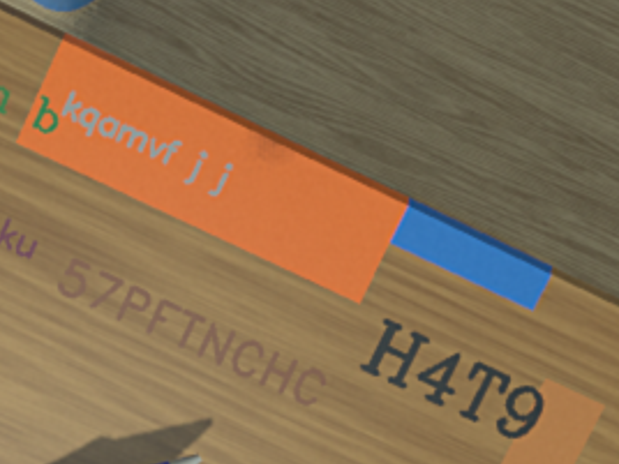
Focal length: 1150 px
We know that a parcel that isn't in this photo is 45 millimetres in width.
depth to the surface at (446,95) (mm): 1213
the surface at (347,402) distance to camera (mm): 270
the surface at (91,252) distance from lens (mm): 254
